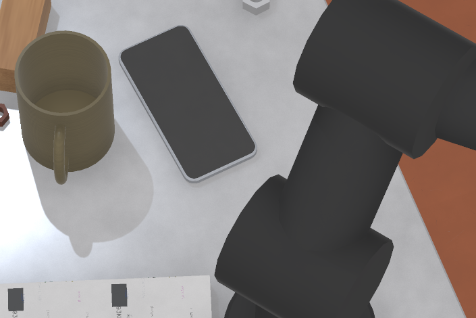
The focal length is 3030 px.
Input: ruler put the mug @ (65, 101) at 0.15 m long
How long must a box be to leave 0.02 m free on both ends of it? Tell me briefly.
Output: That comes to 0.19 m.
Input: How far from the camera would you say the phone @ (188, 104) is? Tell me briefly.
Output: The range from the camera to the phone @ (188, 104) is 3.12 m.
